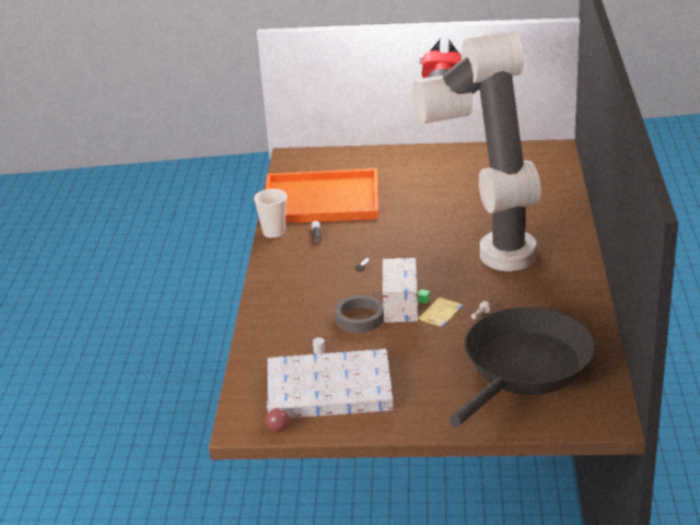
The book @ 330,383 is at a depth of 2.3 m.
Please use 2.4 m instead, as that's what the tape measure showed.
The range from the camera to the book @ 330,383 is 2.4 m.
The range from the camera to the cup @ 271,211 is 2.88 m.
